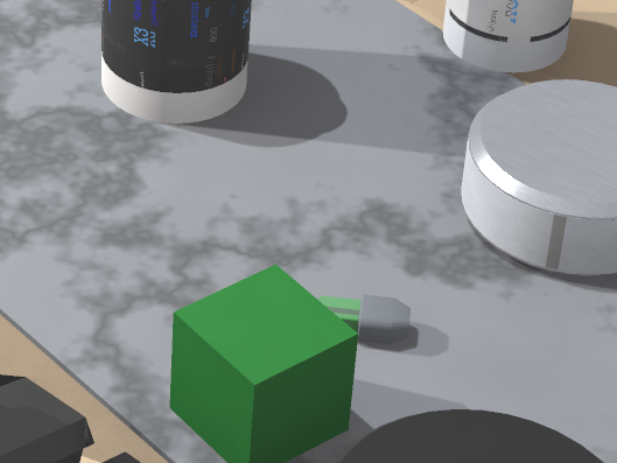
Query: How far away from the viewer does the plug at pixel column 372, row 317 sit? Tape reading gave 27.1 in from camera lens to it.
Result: 27.1 in
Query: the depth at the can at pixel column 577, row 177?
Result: 28.1 in
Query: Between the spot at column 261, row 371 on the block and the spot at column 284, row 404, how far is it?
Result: 0.6 in
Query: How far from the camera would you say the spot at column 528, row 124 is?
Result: 28.9 in
